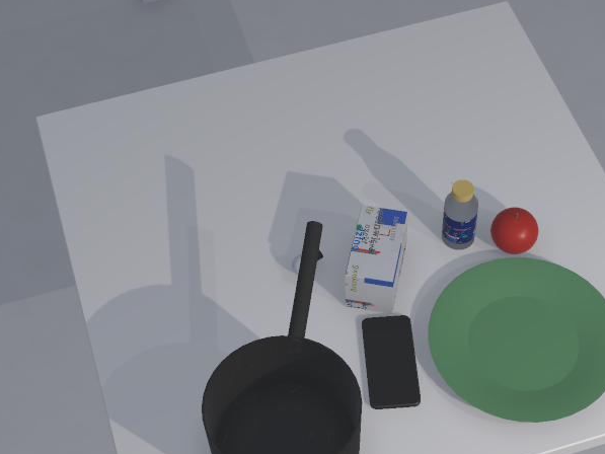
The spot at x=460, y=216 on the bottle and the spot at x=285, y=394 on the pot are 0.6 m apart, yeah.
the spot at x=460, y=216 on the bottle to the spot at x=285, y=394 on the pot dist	0.6 m
